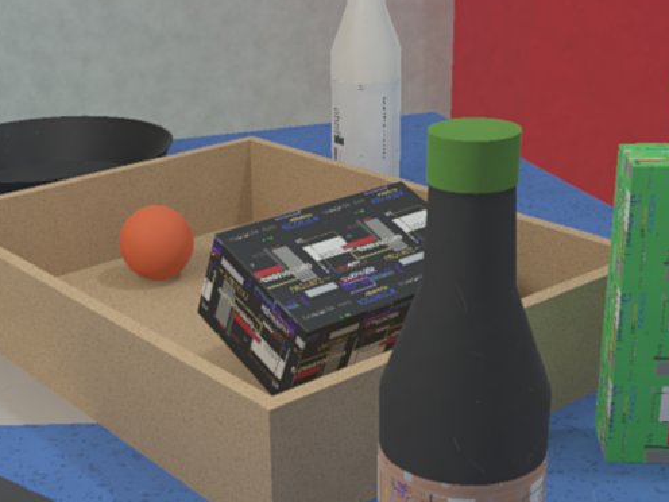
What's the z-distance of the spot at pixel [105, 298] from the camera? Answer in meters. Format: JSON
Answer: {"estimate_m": 0.847}
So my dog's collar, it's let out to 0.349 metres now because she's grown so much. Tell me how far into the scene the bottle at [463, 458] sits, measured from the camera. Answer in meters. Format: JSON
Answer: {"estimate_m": 0.393}
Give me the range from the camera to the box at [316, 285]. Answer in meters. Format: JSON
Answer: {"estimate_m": 0.679}
